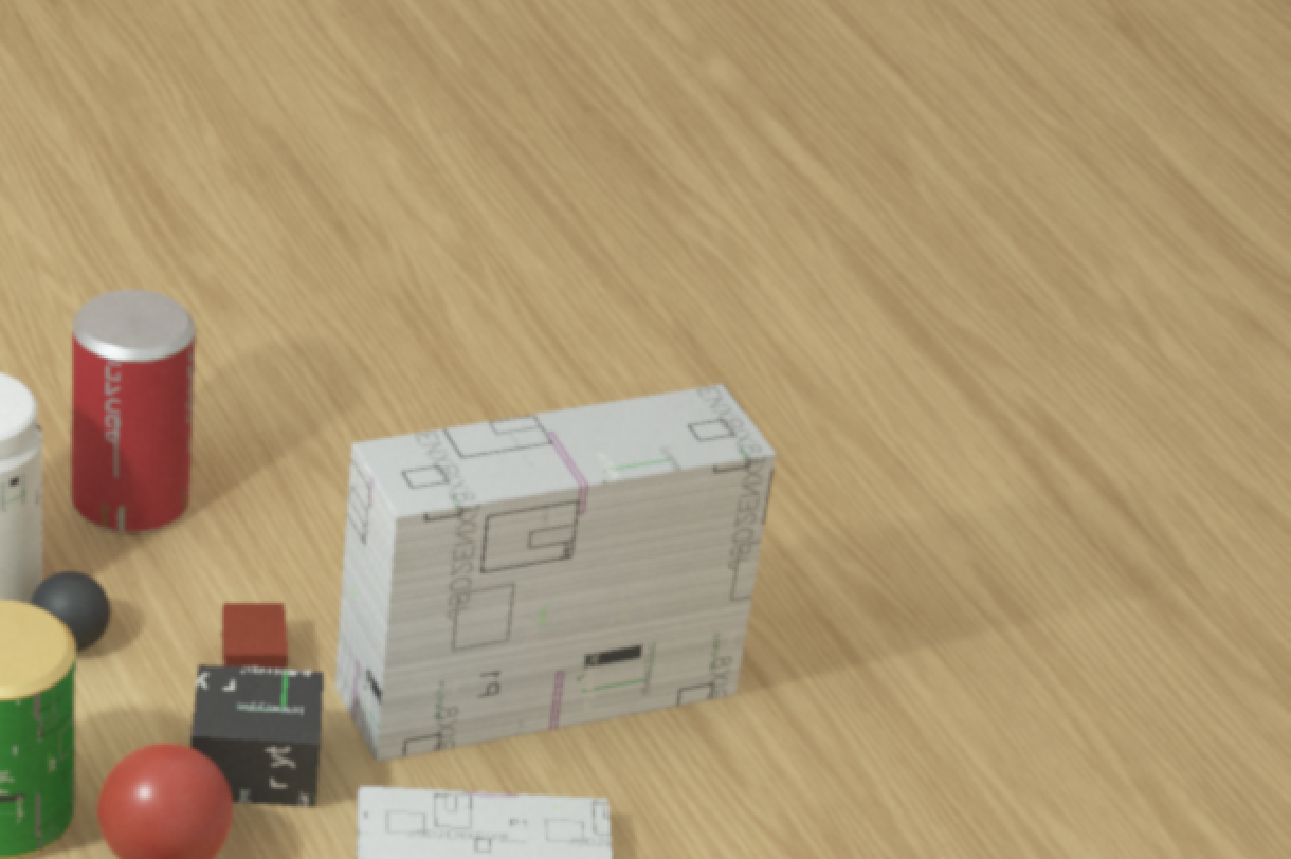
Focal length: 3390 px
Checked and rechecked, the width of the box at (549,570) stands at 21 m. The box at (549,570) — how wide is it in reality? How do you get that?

21 m can't be right, so I'll go by the picture.
Depth ≈ 171.3 cm
Edges: (341, 606), (759, 539)
Size in pixels = √((759 − 341)² + (606 − 539)²) = 423 px
Real size = depth × size in pixels ÷ focal length = 171.3 × 423 ÷ 3390 = 21.4 cm
